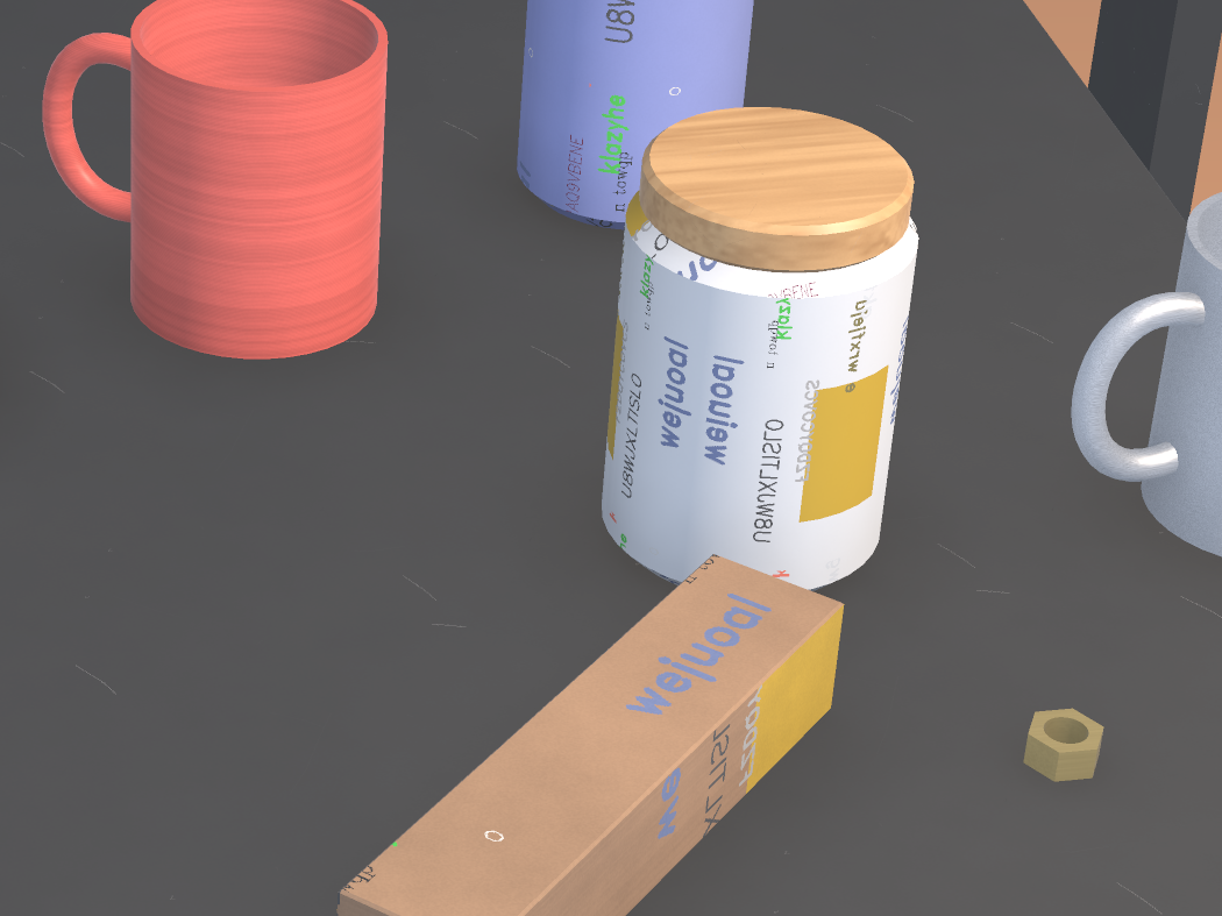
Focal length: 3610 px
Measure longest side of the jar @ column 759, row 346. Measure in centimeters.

13.3 cm

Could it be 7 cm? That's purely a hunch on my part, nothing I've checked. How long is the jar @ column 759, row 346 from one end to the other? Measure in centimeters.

13.3 cm

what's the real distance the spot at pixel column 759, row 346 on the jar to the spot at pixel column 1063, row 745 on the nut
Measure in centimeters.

13.9 cm

